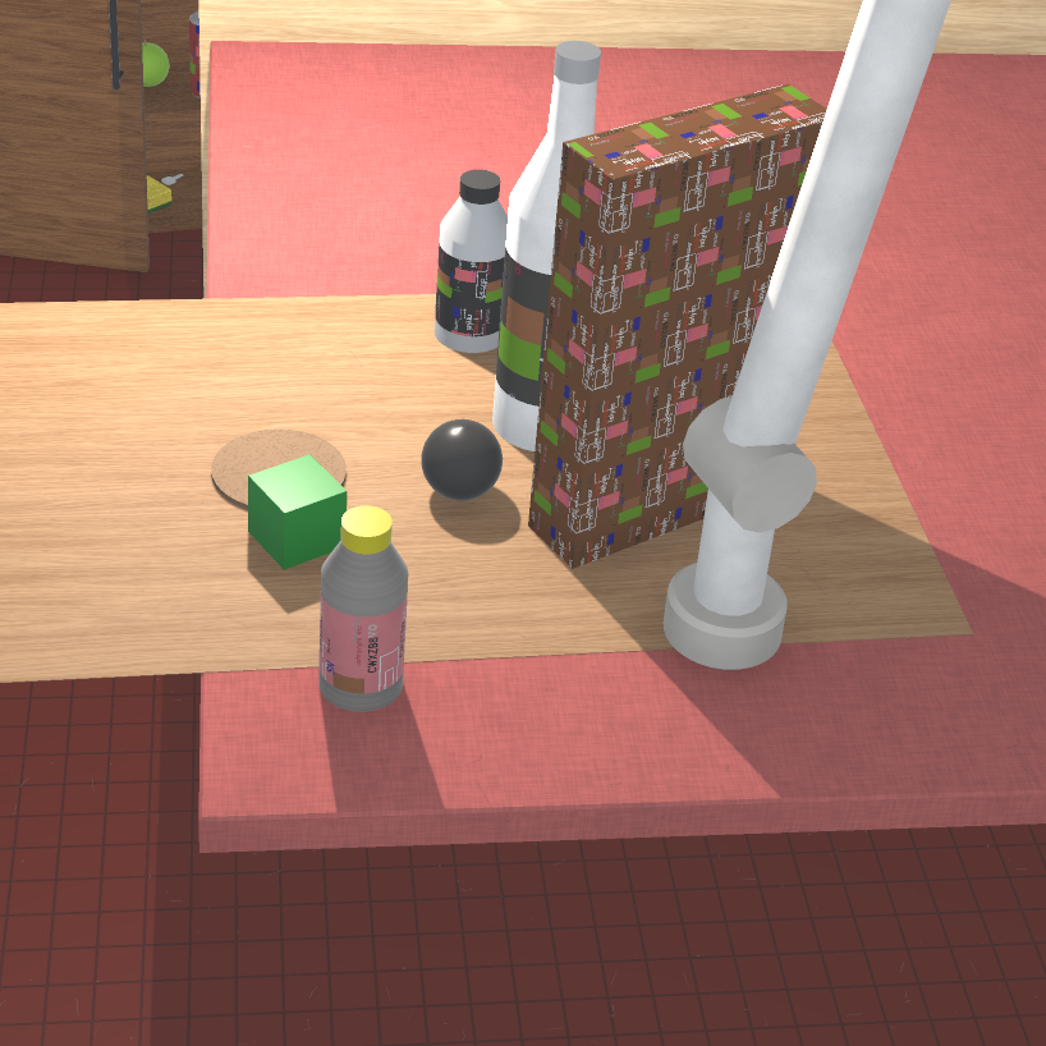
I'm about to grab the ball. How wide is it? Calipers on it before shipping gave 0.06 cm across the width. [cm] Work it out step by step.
0.06 cm can't be right, so I'll go by the picture.
Depth ≈ 148.3 cm
Edges: (421, 460), (501, 460)
Span in pixels = 501 - 421 = 80 px
Focal length ≈ 2160 px
Real span = depth · span in pixels / focal length = 148.3 · 80 / 2160 = 5.5 cm
